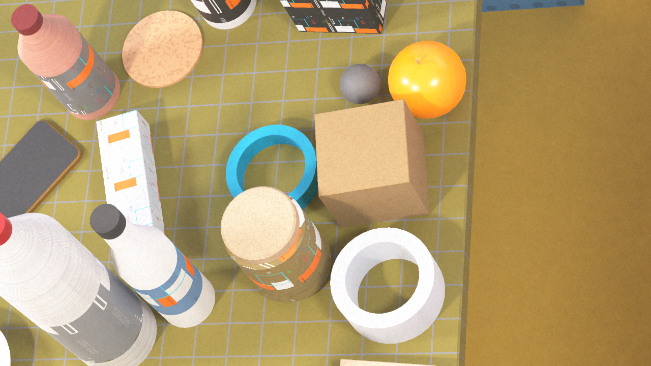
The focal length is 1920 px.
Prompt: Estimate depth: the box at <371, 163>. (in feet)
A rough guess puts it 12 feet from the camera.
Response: 6.3 feet.

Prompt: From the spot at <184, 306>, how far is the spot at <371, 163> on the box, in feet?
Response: 0.8 feet.

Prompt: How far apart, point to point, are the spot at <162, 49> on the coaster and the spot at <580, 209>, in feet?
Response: 2.4 feet.

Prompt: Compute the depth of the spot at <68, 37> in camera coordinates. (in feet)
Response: 6.6 feet.

